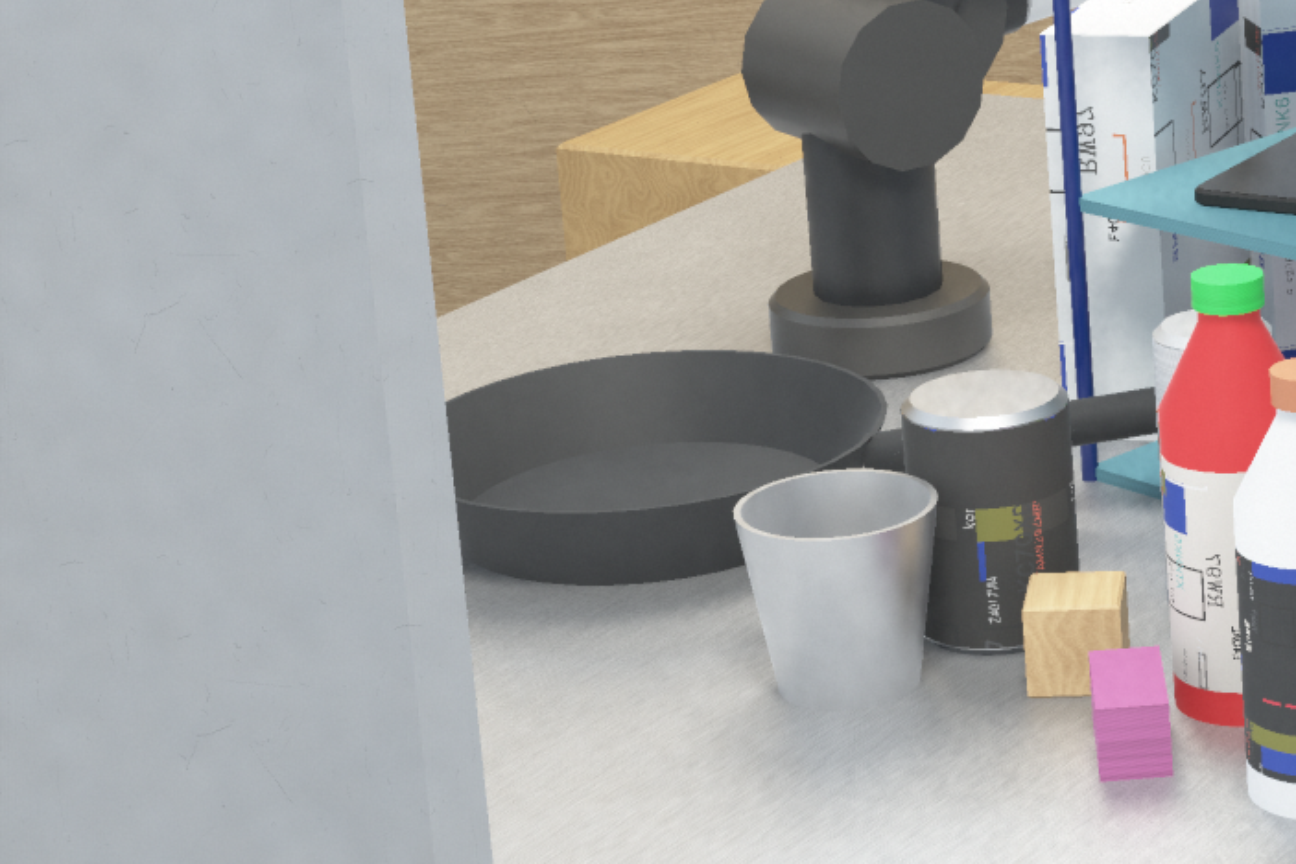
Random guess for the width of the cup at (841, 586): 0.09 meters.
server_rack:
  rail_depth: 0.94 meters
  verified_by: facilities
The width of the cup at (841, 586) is 0.07 meters.
